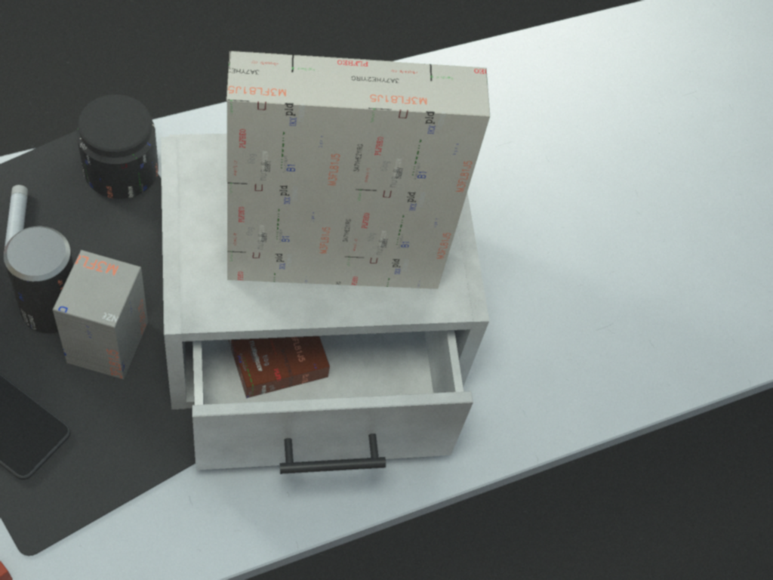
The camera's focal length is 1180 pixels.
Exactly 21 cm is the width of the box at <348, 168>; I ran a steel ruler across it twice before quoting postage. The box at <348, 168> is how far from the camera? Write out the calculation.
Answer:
Physical span = 21.0 cm (given)
Edges: (227, 165), (470, 180)
Span in the image = √((470 - 227)² + (180 - 165)²) = 243 px
Depth = focal length × physical span / span in the image = 1180 × 21.0 / 243 = 102.0 cm
